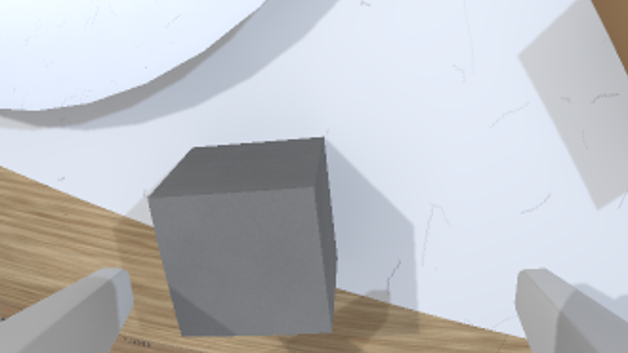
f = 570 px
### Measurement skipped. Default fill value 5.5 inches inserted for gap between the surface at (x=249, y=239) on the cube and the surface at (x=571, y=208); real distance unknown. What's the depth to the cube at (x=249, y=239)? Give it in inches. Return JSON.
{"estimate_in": 5.5}

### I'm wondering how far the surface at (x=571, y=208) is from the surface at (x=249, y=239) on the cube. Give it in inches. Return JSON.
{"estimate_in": 4.2}

